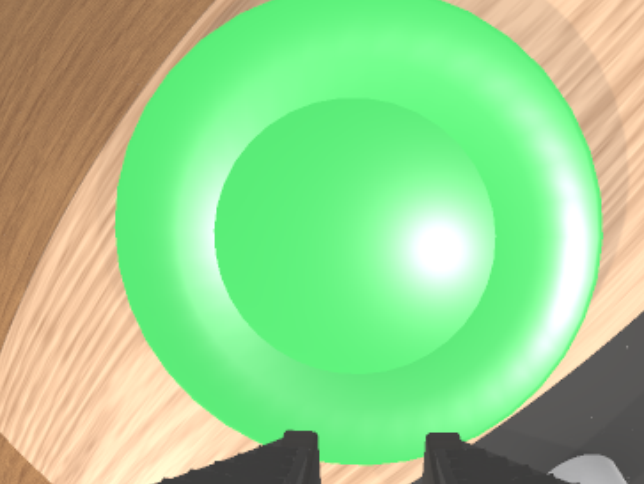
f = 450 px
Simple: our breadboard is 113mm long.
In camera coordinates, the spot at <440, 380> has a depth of 239mm.
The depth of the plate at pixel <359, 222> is 233mm.
